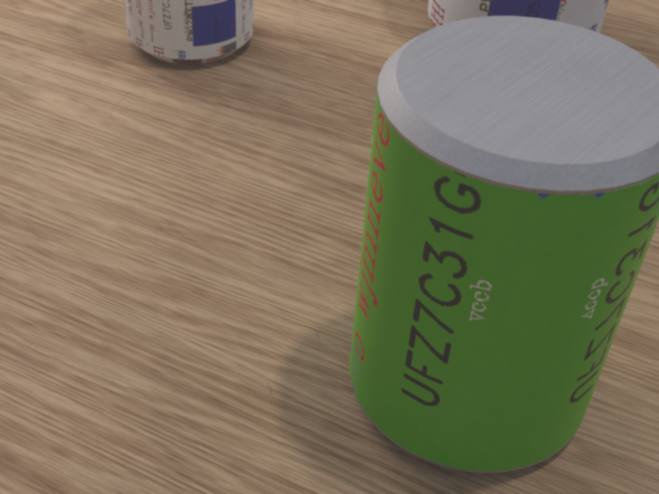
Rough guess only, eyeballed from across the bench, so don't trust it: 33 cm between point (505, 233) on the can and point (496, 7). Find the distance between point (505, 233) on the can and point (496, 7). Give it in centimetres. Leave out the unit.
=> 24.5
